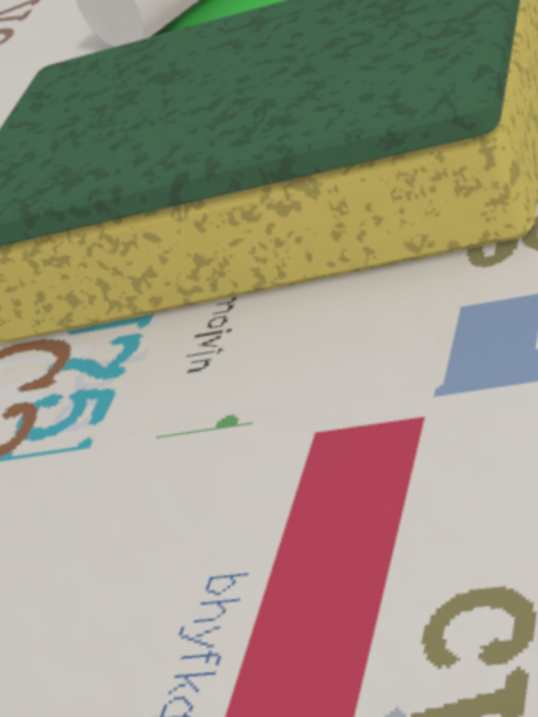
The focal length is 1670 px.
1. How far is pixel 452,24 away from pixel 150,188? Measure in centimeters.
The distance is about 6.4 cm.
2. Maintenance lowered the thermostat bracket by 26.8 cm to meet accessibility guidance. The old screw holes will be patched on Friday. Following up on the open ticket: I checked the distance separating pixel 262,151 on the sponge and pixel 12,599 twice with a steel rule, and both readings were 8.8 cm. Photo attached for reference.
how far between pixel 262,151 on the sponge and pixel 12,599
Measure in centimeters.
I get 8.8 cm.
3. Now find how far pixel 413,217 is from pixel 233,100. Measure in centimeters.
It comes to 4.6 cm.
